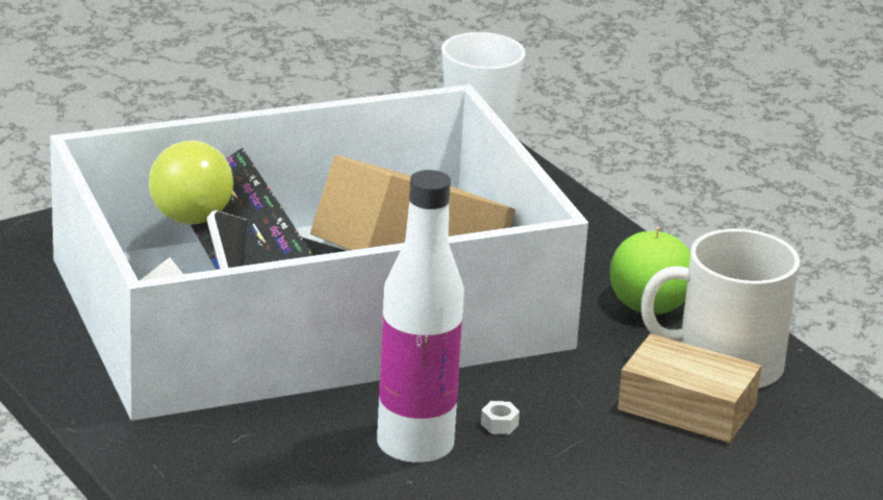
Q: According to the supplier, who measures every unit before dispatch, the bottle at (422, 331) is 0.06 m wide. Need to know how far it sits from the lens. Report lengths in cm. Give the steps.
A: Physical size = 6.0 cm (as stated)
Endpoints: (383, 313), (462, 318)
Size in pixels = sqrt((462 - 383)^2 + (318 - 313)^2) = 79 px
Focal length: about 2520 px
Distance from the camera = focal length * physical size / size in pixels = 2520 * 6.0 / 79 = 191.4 cm
